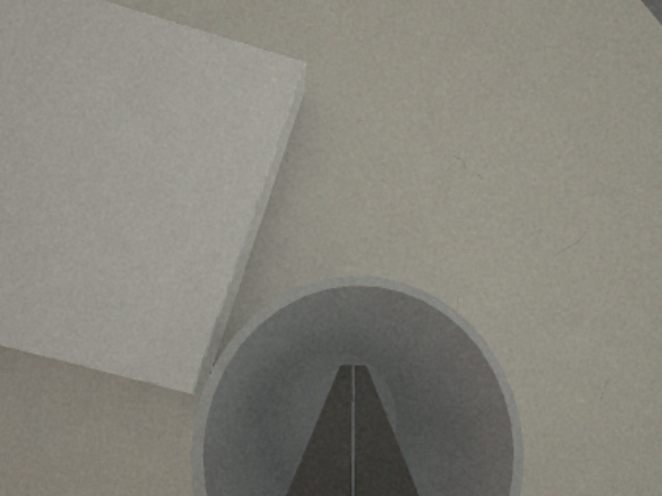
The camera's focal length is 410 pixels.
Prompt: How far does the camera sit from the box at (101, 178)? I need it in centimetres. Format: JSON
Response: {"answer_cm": 18.4}

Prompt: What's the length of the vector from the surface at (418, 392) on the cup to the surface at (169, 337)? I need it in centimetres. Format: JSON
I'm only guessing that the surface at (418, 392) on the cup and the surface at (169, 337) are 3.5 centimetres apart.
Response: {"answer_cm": 10.2}

